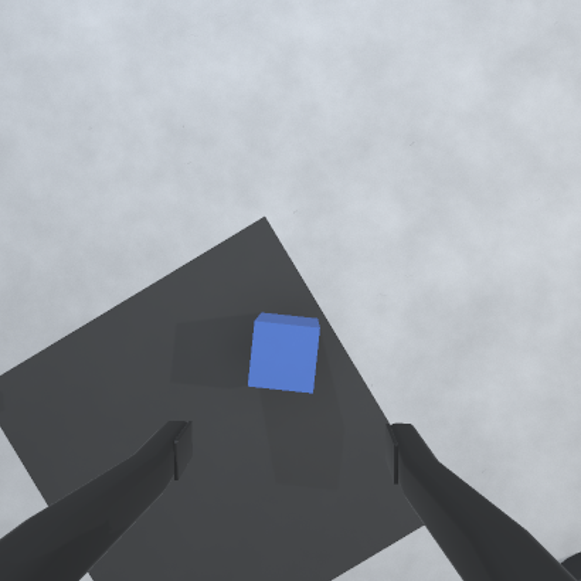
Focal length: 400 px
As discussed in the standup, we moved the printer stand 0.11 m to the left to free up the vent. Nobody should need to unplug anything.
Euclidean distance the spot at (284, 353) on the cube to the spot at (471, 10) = 0.28 m.
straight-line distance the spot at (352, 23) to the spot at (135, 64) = 0.16 m.
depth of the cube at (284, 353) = 0.26 m.
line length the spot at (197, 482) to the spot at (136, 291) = 0.15 m.
